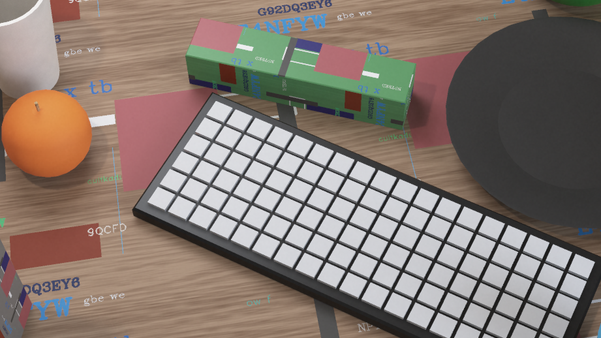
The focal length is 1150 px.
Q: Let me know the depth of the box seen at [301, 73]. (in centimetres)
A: roughly 96.1cm
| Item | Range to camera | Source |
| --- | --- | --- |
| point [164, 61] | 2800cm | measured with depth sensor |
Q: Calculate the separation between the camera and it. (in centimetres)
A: About 102.1cm, going by the photo. Is 2800cm a typo?
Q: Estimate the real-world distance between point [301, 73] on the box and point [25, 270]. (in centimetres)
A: roughly 27.3cm
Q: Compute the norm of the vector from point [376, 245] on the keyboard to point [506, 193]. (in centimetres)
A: roughly 11.6cm
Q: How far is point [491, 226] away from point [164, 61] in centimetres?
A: roughly 32.5cm
